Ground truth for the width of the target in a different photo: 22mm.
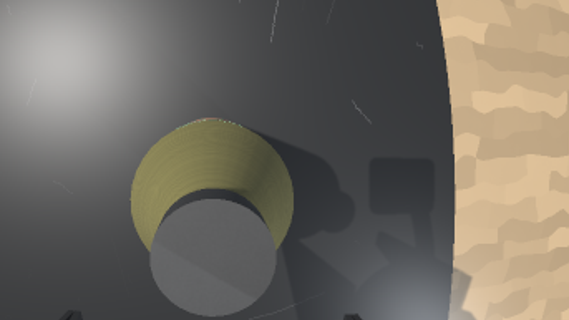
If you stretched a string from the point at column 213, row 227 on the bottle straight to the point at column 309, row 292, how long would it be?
about 236mm
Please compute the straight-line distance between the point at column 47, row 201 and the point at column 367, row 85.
about 256mm
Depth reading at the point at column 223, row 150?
about 127mm
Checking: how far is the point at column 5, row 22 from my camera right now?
about 235mm
